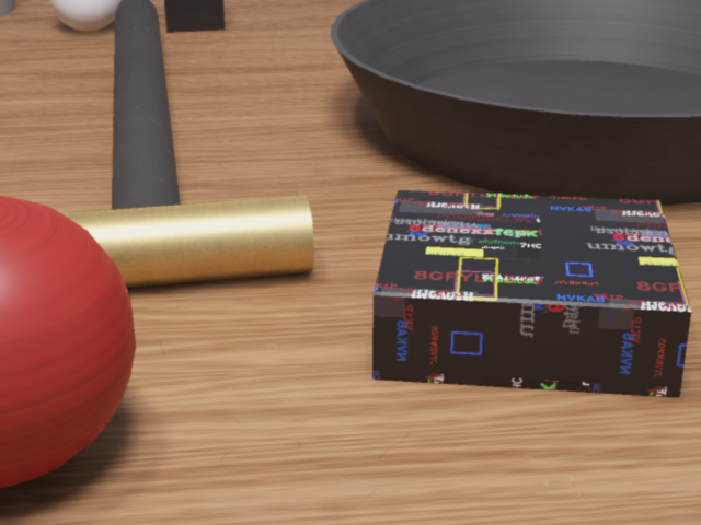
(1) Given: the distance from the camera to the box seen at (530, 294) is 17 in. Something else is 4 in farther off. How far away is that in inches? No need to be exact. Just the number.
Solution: 21
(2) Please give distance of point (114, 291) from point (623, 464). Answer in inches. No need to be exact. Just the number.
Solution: 7
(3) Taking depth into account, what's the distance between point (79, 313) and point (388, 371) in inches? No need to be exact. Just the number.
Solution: 5
